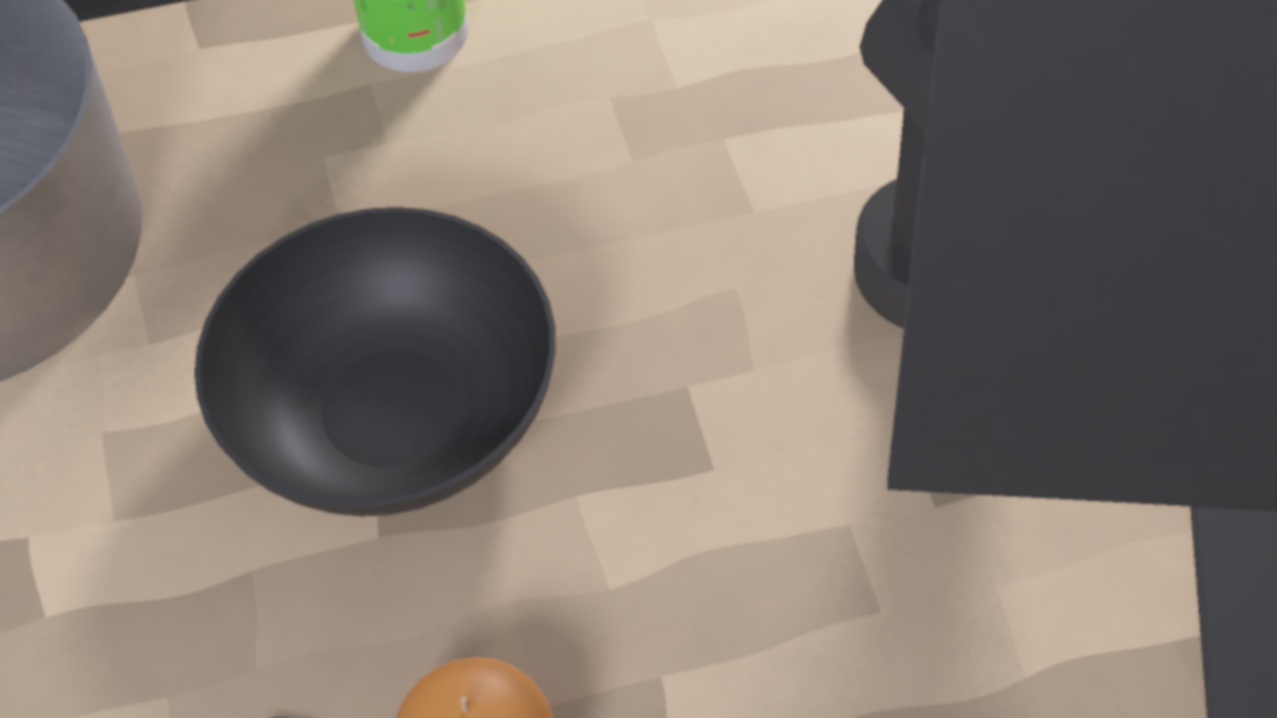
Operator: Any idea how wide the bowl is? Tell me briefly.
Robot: Around 17 centimeters, I'd say.
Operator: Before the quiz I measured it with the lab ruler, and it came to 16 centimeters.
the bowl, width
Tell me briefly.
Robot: 16 centimeters, going by the figure you gave.
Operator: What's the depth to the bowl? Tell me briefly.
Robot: That's 95.7 centimeters.
